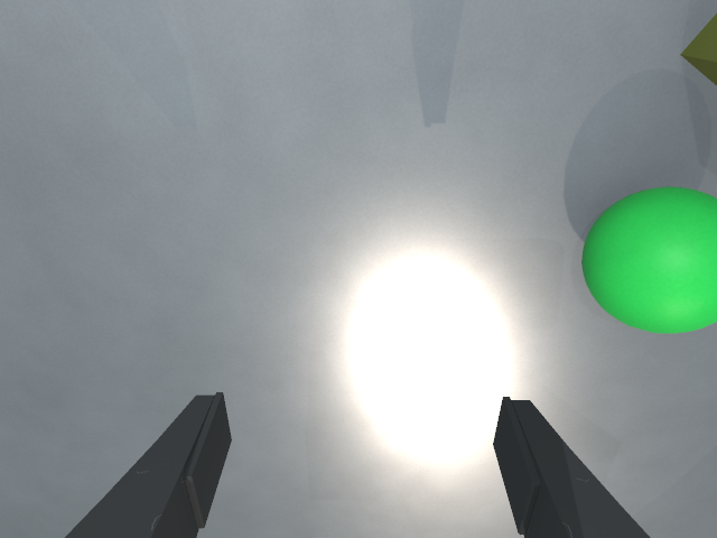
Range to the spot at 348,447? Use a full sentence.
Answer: The distance from the camera to the spot at 348,447 is 21.3 centimeters.
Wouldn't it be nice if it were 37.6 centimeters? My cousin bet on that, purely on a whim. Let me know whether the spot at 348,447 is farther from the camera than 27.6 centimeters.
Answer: No.
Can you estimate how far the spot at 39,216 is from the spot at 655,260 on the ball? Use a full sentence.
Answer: In the real scene, the spot at 655,260 on the ball and the spot at 39,216 are separated by 18.5 centimeters, point to point.
